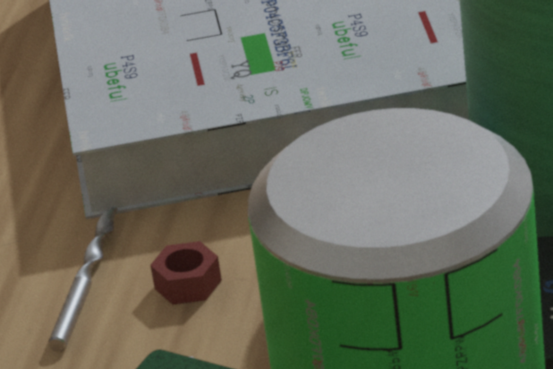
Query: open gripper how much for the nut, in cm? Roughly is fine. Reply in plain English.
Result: The width of the nut is 2 cm.
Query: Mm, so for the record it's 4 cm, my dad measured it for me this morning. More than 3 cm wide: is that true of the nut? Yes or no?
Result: yes
